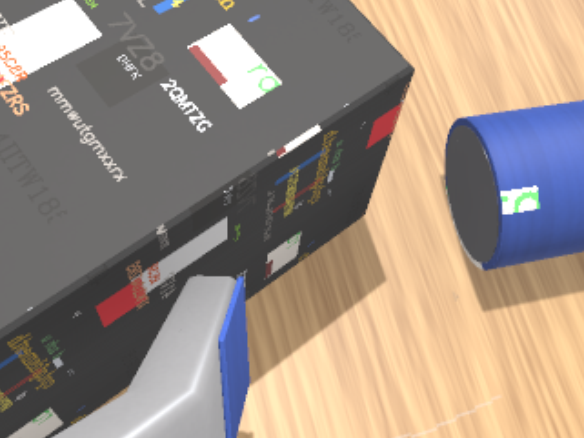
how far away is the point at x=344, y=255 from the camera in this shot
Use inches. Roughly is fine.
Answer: Roughly 8 inches
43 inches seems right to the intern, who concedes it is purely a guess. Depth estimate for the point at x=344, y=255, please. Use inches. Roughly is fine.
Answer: Roughly 8 inches
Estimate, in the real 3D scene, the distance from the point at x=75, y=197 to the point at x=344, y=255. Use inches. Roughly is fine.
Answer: Roughly 3 inches
